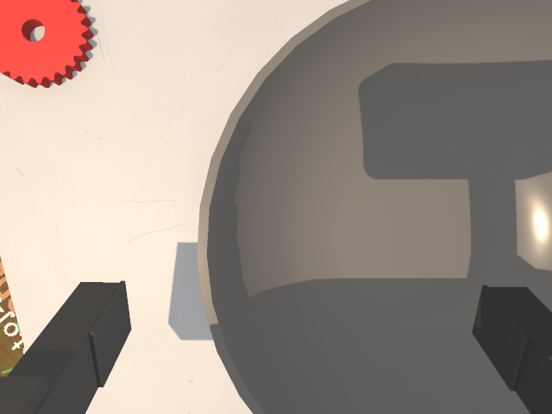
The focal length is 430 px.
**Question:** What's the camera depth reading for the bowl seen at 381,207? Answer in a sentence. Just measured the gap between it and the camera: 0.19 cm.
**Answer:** I think there's been a mix-up: it looks like 0.19 m, not 0.19 cm.

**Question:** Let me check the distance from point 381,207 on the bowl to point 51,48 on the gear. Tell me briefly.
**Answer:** Somewhere around 0.155 m.

